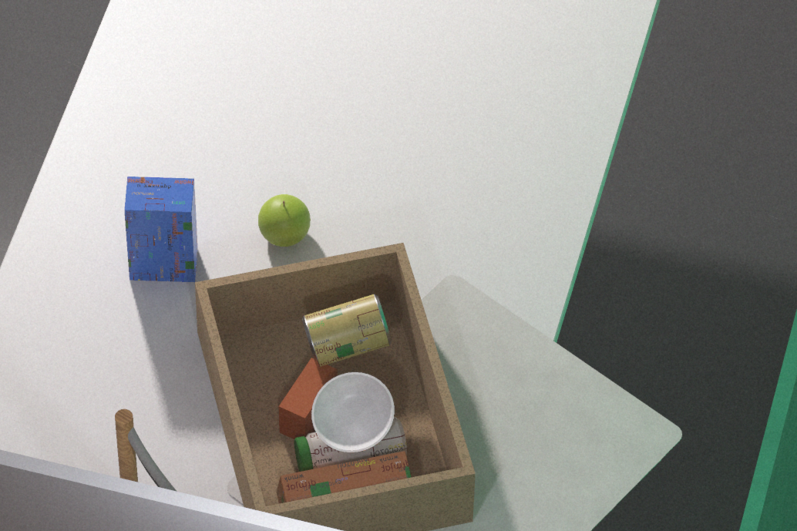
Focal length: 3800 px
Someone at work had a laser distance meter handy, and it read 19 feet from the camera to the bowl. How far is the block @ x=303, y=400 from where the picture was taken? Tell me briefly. Measured from the camera, the block @ x=303, y=400 is 19.1 feet away.
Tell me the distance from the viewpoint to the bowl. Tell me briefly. The range from the camera to the bowl is 19 feet.
